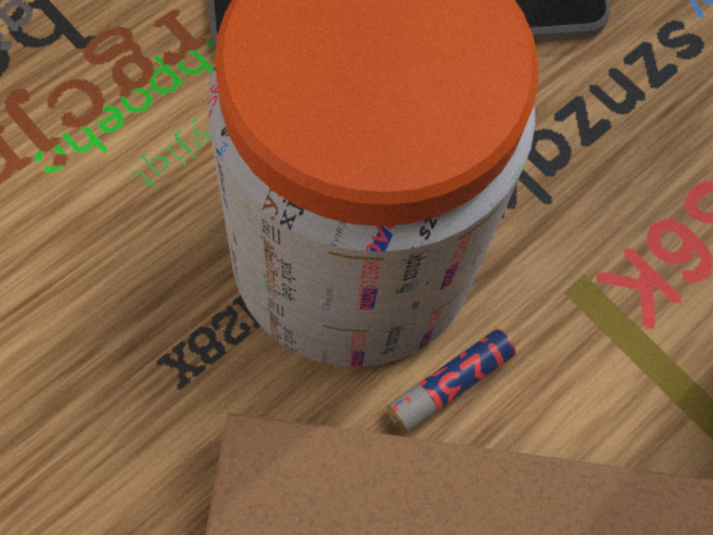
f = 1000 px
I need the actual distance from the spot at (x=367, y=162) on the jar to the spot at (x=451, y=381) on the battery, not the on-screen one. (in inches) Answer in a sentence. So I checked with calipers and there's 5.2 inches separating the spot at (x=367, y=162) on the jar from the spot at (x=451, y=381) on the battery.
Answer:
Going straight from the spot at (x=367, y=162) on the jar to the spot at (x=451, y=381) on the battery covers 5.2 inches.
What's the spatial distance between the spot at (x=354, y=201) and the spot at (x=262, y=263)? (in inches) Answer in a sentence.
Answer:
The direct distance between the spot at (x=354, y=201) and the spot at (x=262, y=263) works out to 2.6 inches.
